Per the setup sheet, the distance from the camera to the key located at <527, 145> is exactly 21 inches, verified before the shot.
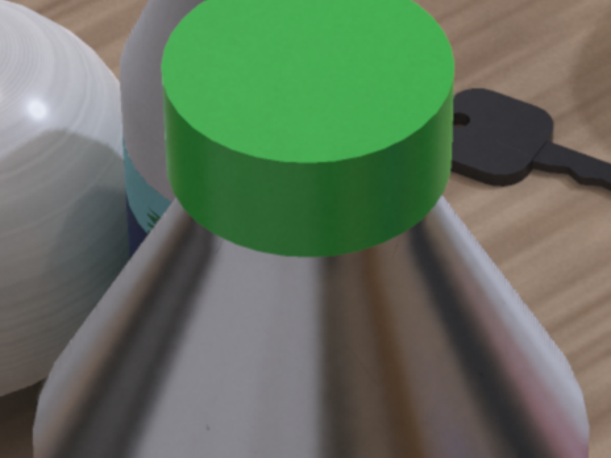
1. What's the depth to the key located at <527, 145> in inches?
21 inches
